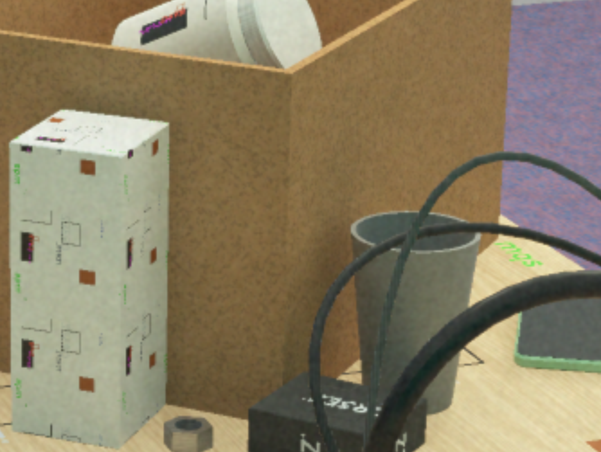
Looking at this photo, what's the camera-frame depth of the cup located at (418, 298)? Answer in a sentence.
The distance from the camera to the cup located at (418, 298) is 1.588 m.
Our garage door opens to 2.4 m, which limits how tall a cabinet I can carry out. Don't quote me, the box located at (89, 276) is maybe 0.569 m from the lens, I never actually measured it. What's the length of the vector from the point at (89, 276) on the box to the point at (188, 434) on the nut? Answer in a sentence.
Going straight from the point at (89, 276) on the box to the point at (188, 434) on the nut covers 0.111 m.
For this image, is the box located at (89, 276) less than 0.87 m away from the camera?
nope
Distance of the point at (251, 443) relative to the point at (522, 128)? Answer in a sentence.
Measured in 3D, the distance from the point at (522, 128) to the point at (251, 443) is 3.532 m.
